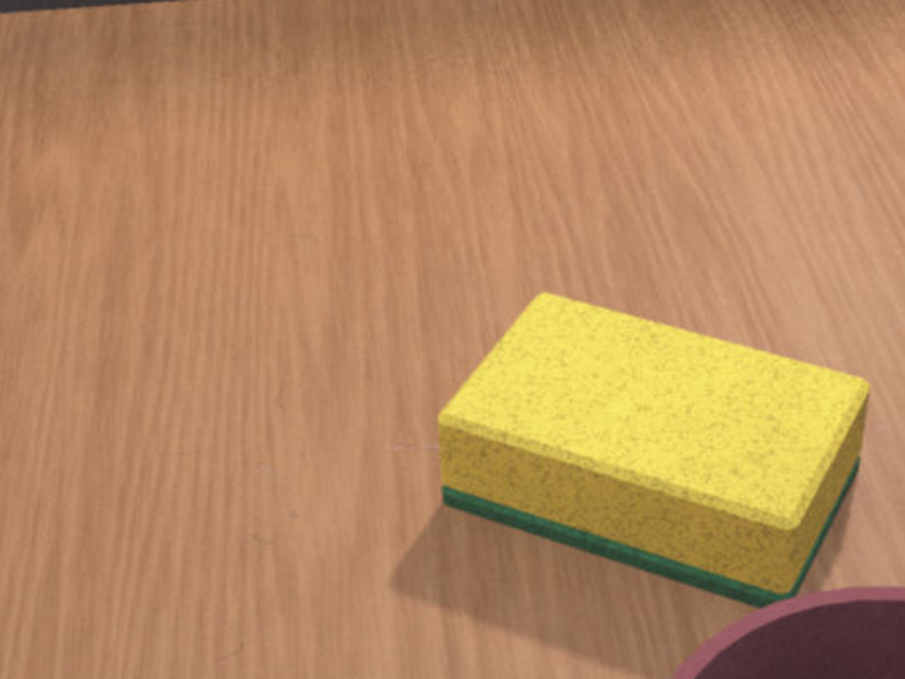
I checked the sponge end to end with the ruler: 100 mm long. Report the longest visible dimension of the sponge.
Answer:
100 mm.
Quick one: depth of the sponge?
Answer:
419 mm.
